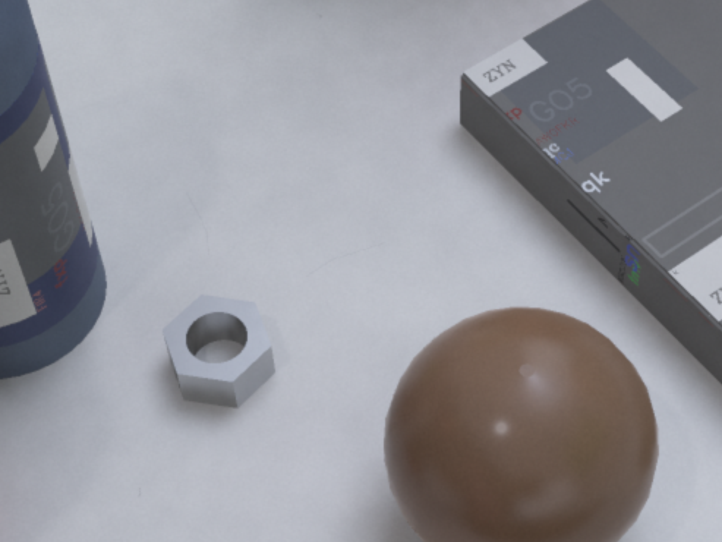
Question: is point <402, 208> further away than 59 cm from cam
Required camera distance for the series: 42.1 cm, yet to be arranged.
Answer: no

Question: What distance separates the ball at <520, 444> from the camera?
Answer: about 37.4 cm

